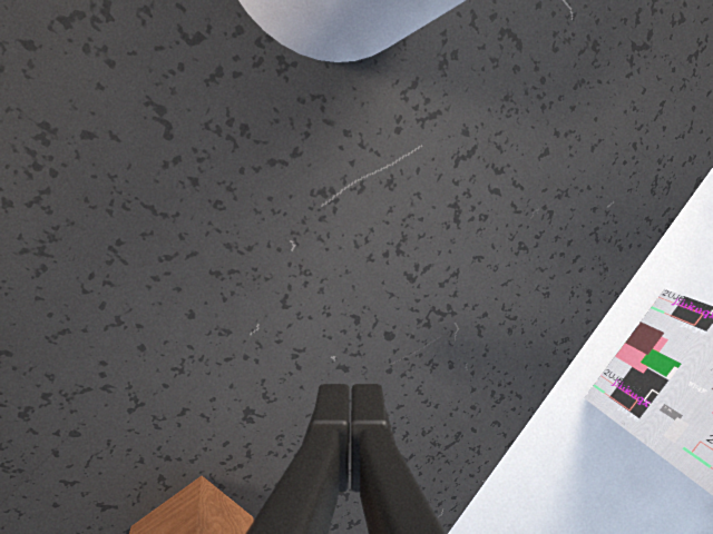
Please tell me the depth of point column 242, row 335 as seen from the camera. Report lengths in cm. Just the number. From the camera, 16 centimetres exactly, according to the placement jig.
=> 16
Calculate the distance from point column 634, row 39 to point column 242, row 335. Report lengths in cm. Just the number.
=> 20.8
